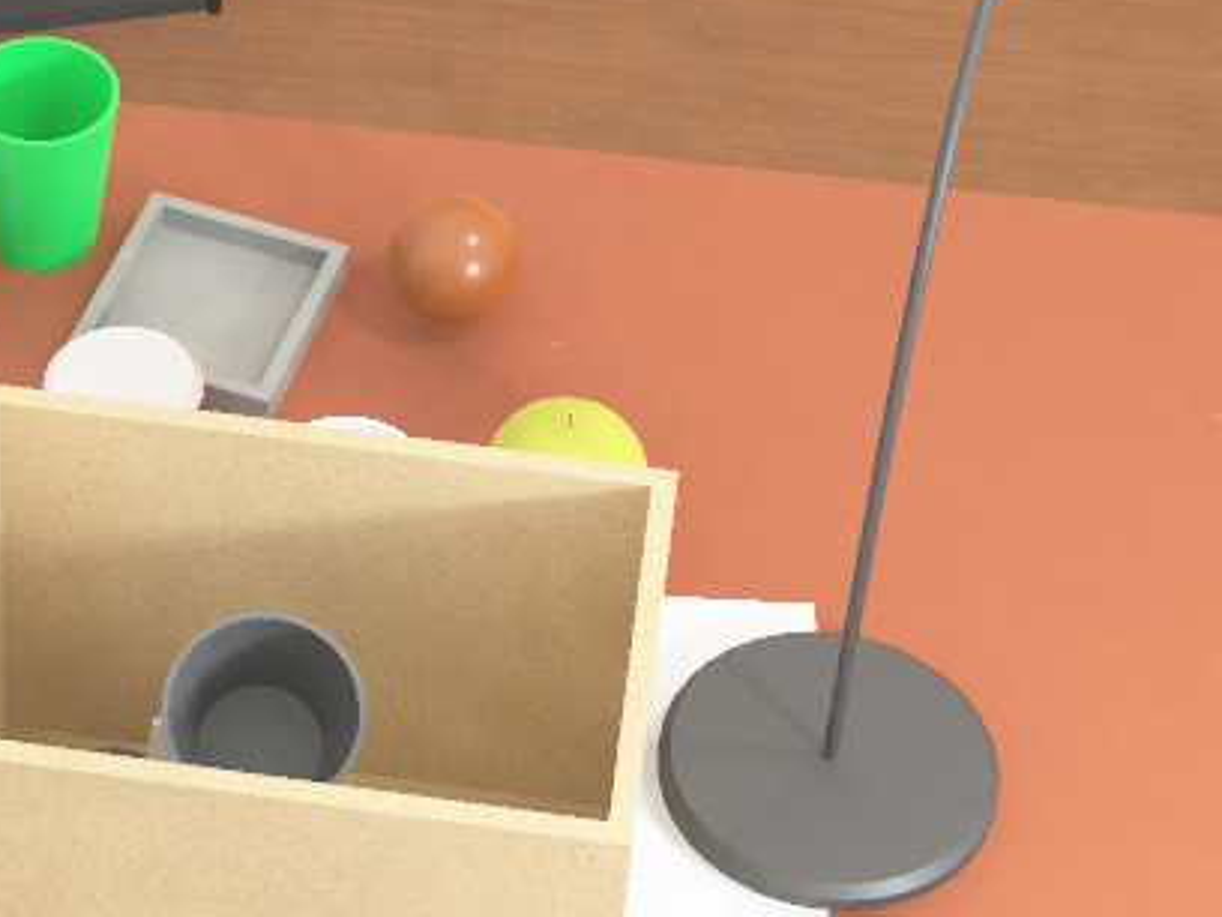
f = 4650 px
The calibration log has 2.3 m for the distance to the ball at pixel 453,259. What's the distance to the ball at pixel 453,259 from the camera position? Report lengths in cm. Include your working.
Distance from the camera = 230.0 cm (your figure)
No estimate is needed, so the answer is 230.0 cm.
